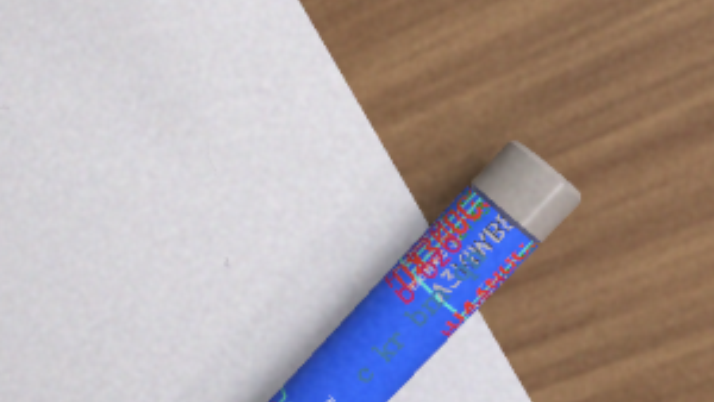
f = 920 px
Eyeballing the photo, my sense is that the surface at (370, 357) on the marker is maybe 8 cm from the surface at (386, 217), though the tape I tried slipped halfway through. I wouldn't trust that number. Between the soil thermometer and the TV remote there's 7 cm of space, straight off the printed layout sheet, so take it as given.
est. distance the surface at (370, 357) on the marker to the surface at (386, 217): 3 cm
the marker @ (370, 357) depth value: 18 cm
